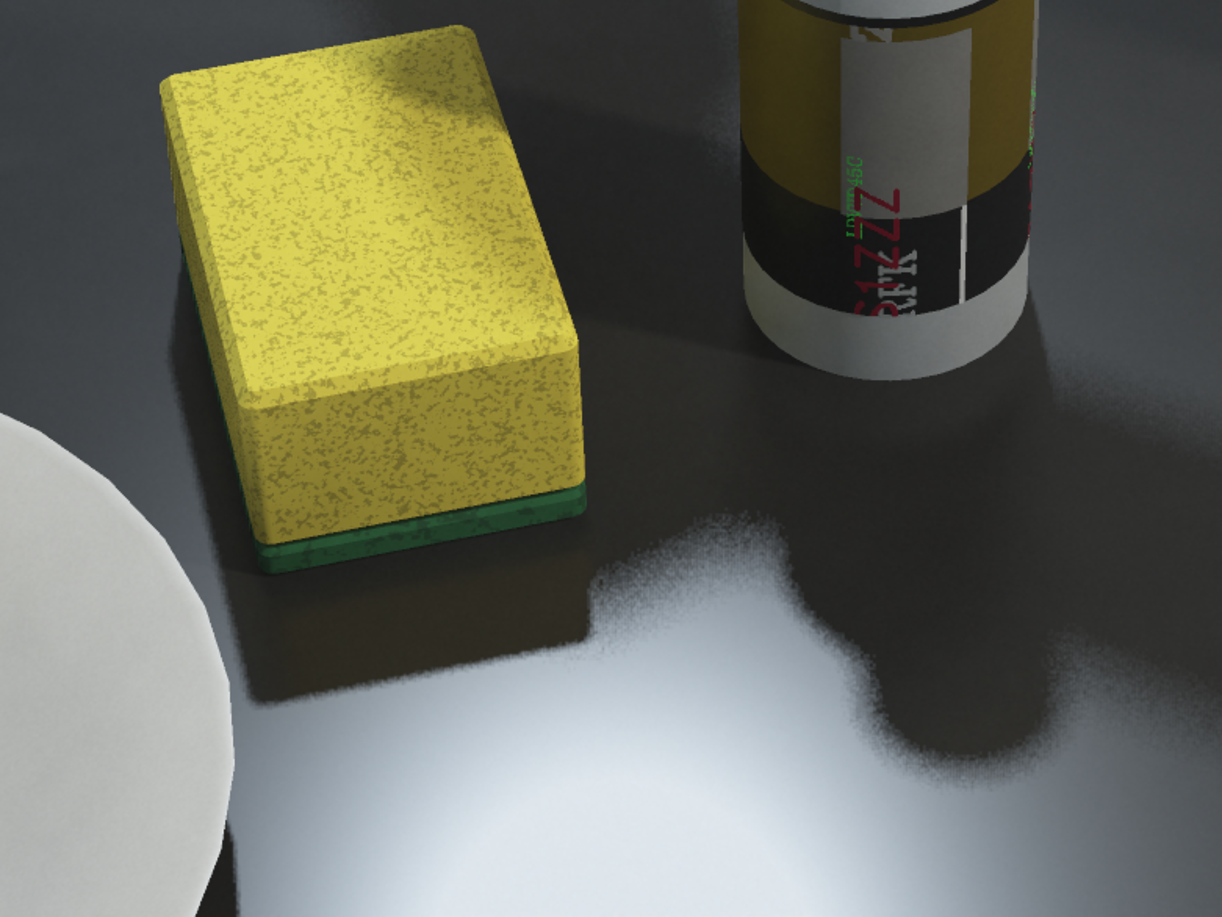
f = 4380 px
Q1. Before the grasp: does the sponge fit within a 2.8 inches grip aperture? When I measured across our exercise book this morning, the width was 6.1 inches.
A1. yes

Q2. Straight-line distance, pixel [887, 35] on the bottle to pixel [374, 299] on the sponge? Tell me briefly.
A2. Looks like 3.7 inches.

